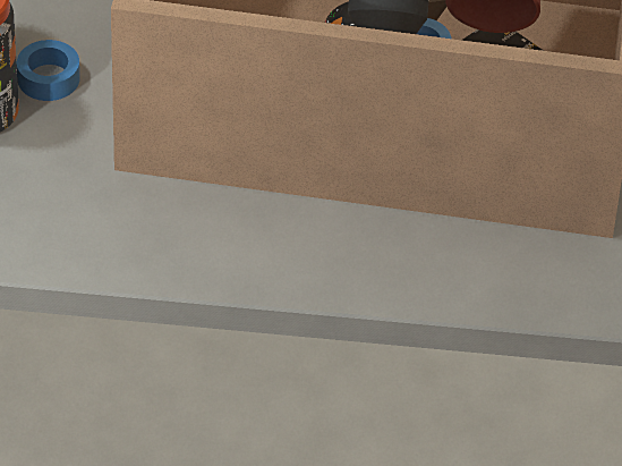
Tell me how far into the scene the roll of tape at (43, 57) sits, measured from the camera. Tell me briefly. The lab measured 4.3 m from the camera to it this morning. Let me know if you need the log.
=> You said it's 4.3 m.
